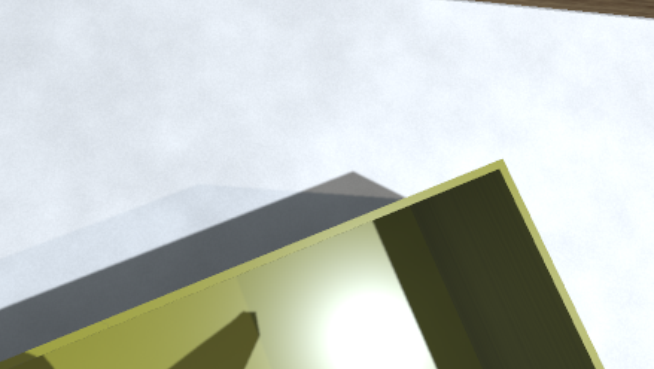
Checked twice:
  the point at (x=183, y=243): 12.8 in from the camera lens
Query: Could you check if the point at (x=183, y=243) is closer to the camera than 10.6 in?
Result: no
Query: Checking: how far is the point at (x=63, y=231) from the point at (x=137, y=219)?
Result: 1.4 in
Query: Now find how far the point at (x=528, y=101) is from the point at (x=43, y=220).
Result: 10.4 in
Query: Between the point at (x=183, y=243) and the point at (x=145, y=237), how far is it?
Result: Straight line: 0.8 in.
